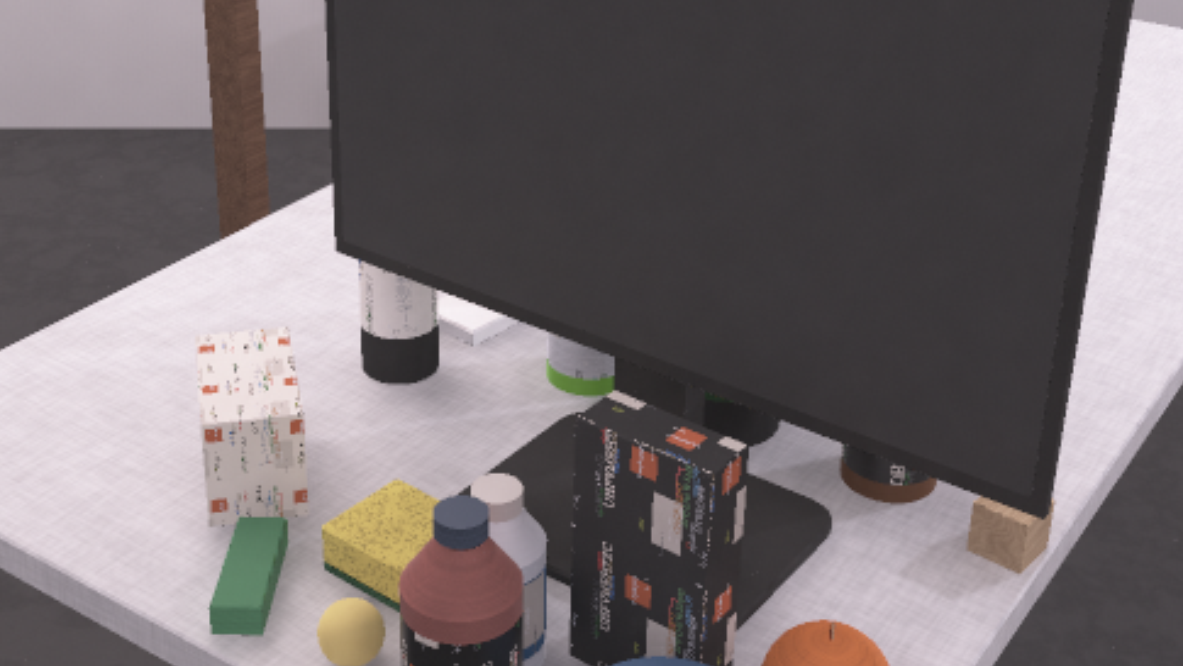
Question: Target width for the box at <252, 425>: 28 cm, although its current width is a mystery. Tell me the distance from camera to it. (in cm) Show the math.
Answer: True span ≈ 6.4 cm
Opposite edges: (203, 430), (303, 422)
Span in pixels = √((303 - 203)² + (430 - 422)²) = 100 px
Focal length ≈ 1680 px
Depth = focal length × true span / span in pixels = 1680 × 6.4 / 100 = 107.5 cm
